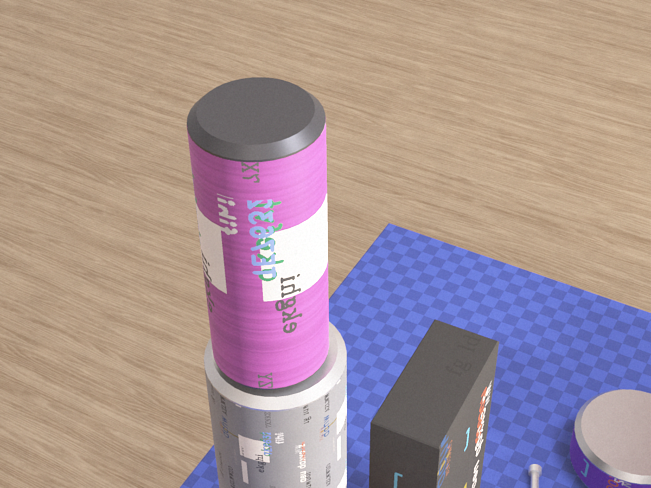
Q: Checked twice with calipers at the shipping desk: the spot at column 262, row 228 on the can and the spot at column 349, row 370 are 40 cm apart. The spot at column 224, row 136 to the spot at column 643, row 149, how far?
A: I get 187 cm.
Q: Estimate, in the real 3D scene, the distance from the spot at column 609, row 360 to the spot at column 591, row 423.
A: I get 9.1 cm.
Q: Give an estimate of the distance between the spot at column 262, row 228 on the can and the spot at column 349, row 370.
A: It's 40 cm, as stated.
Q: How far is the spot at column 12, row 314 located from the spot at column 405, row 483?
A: It comes to 136.5 cm.
